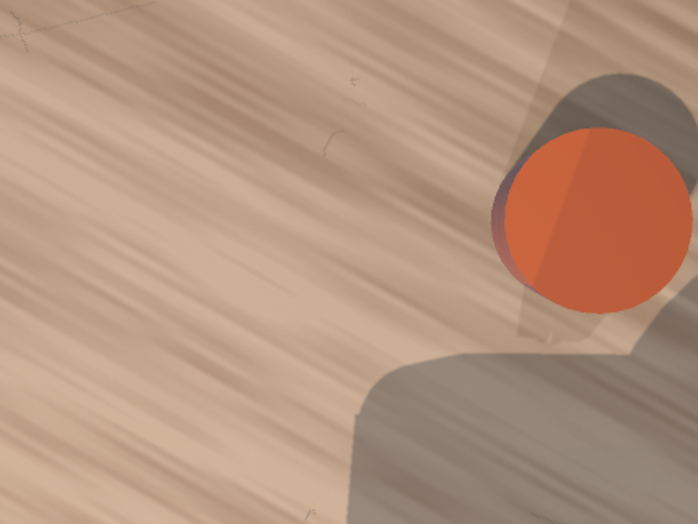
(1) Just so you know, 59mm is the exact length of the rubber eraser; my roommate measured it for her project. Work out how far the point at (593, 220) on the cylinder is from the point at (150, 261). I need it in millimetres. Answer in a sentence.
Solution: The straight-line distance between the point at (593, 220) on the cylinder and the point at (150, 261) is 69mm.
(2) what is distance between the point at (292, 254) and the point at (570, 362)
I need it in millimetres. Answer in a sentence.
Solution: Taking depth into account, the point at (292, 254) and the point at (570, 362) are 46mm apart.
